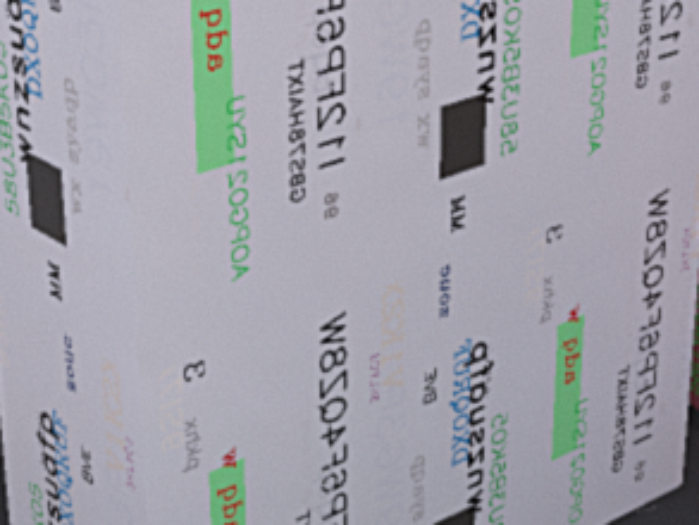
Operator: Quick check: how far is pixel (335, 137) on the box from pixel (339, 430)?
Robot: 6.8 cm
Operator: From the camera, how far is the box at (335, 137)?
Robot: 37.1 cm
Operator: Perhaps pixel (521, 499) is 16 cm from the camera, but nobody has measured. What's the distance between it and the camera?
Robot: 45.1 cm
